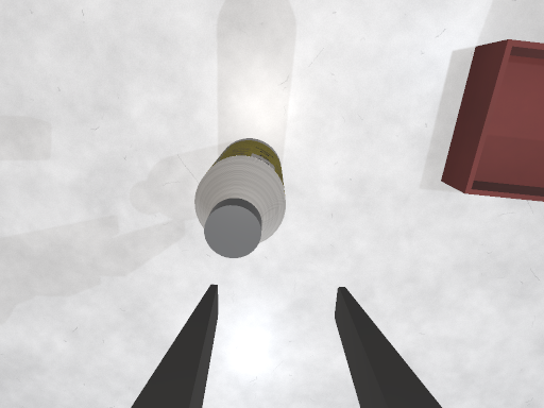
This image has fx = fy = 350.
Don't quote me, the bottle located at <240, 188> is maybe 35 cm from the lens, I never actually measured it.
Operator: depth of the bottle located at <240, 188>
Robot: 20.1 cm
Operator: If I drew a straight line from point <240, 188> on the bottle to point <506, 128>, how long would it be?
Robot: 26 cm
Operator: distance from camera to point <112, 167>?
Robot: 32.7 cm
